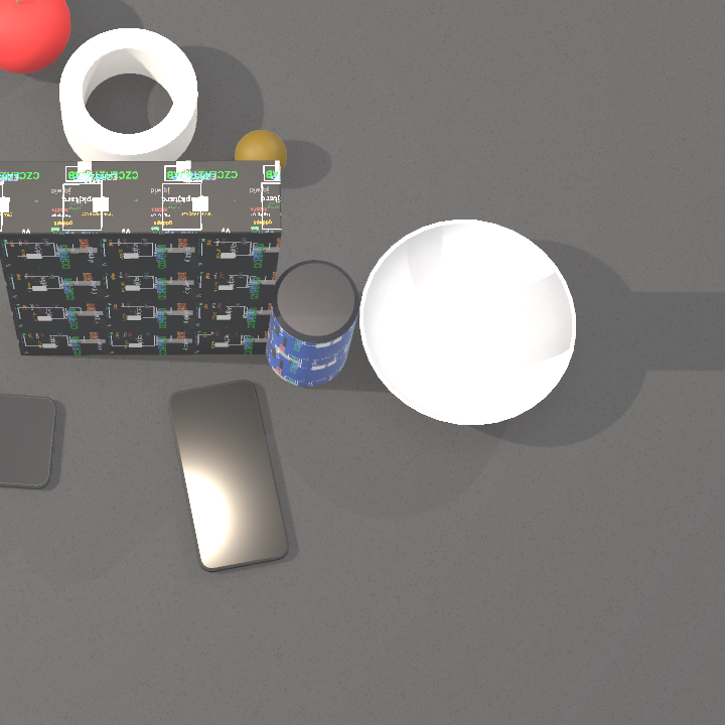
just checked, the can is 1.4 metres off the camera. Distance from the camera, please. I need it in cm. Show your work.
Distance from the camera = 140.0 cm (given)
There's nothing to calculate: the depth is 140.0 cm.
